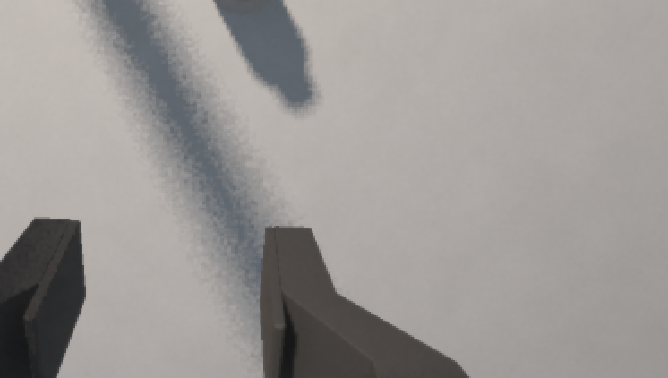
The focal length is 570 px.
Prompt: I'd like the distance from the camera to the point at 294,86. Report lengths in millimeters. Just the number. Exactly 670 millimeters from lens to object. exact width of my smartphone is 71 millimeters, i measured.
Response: 670

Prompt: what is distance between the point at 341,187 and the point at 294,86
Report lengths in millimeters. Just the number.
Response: 142

